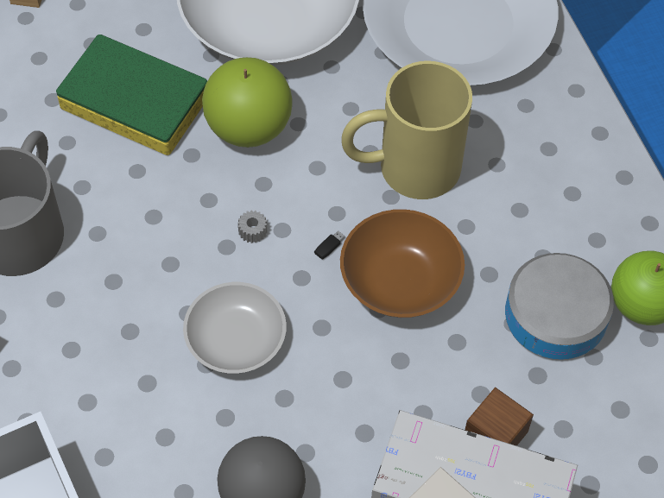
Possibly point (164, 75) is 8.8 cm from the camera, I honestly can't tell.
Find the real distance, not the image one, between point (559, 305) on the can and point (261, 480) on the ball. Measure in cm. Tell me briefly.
Straight line: 28.7 cm.
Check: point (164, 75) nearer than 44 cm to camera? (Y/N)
N
